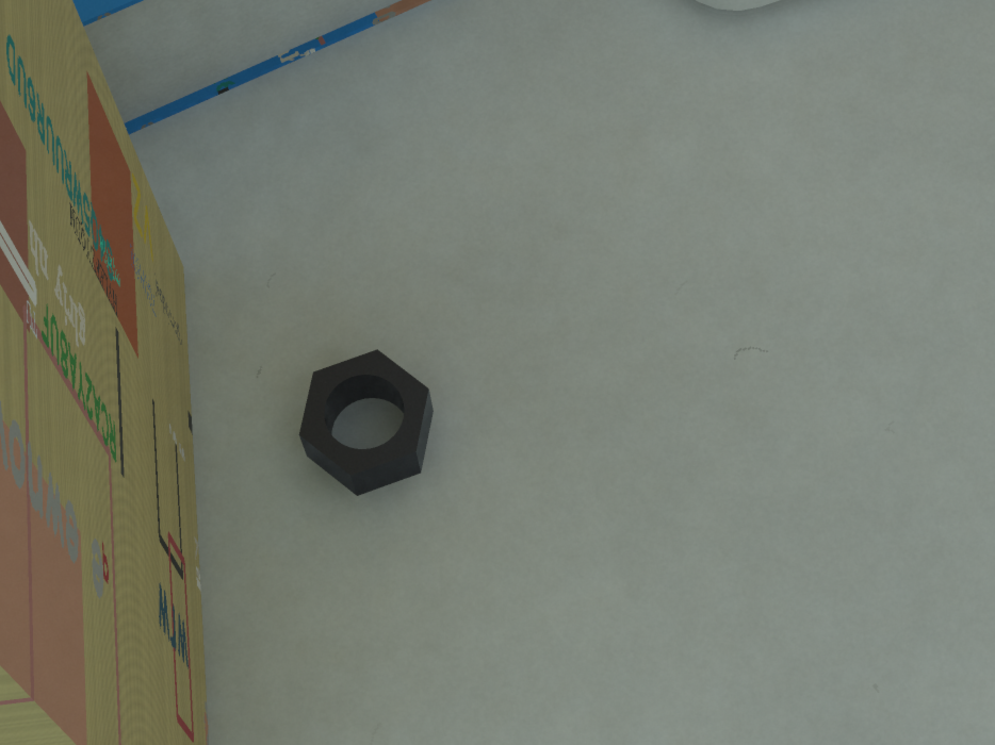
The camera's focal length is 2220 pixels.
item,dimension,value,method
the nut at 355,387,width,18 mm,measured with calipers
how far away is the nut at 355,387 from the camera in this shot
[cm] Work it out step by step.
Physical size = 1.8 cm (as stated)
Edges: (302, 445), (431, 399)
Size in pixels = √((431 − 302)² + (445 − 399)²) = 137 px
Depth = focal length × physical size ÷ size in pixels = 2220 × 1.8 ÷ 137 = 29.2 cm
